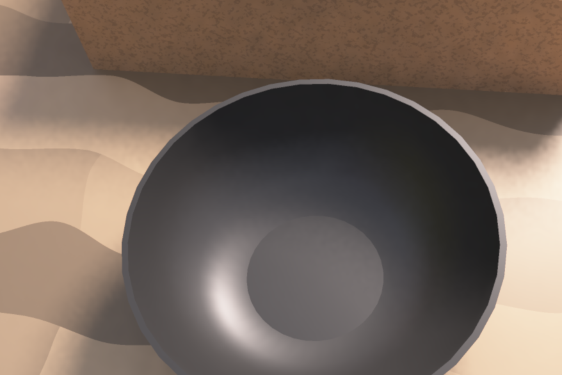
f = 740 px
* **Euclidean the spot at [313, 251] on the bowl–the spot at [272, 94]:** 8.5 cm
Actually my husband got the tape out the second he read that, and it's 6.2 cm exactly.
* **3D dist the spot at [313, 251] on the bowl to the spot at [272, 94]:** 6.2 cm
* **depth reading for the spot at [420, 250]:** 27.8 cm
